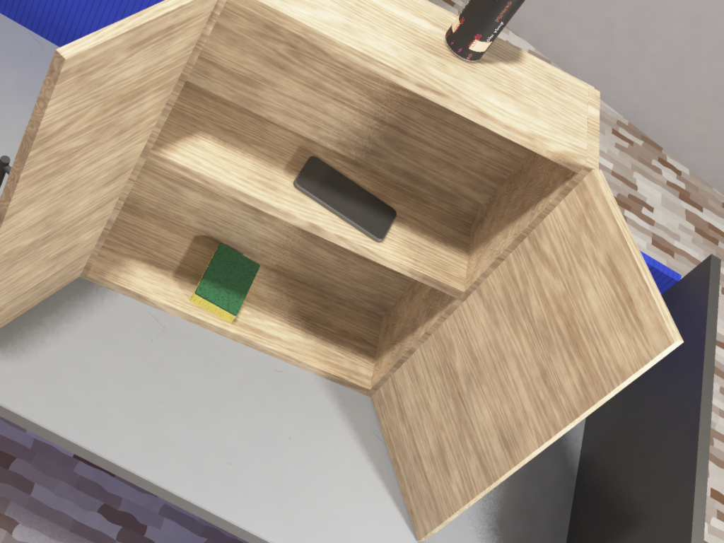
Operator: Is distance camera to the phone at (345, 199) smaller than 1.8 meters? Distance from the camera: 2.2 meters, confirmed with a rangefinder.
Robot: Nope.
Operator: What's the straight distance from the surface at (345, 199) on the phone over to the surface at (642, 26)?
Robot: 3.77 meters.
